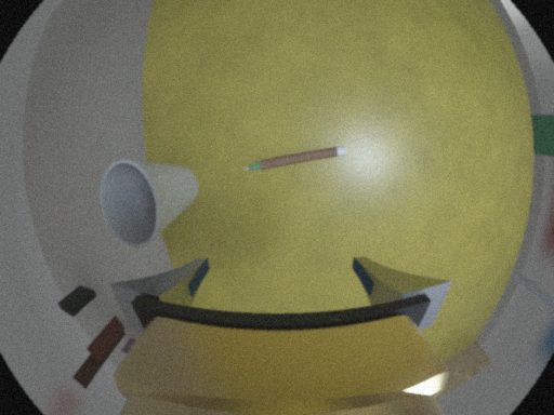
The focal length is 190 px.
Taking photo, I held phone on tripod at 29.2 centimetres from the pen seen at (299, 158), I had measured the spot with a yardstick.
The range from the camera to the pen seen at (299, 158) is 29.2 centimetres.
